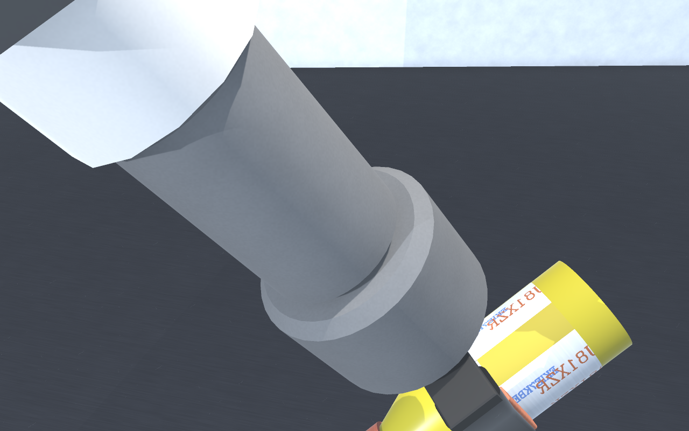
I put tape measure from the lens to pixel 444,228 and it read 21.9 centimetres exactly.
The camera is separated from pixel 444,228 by 21.9 centimetres.
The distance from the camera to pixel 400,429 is 30.3 centimetres.
